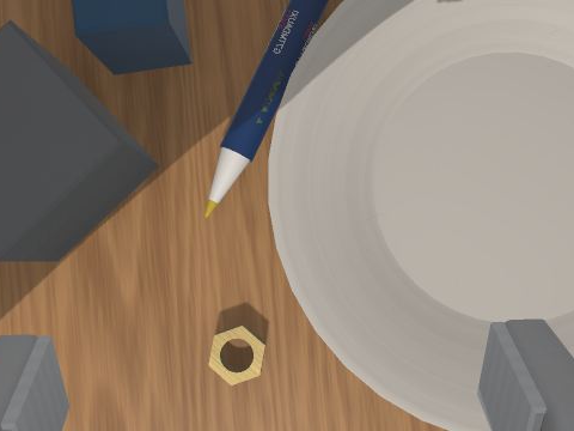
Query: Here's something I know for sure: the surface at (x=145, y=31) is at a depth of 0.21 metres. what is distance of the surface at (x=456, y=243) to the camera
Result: 0.24 metres
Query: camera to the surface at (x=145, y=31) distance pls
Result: 0.21 metres
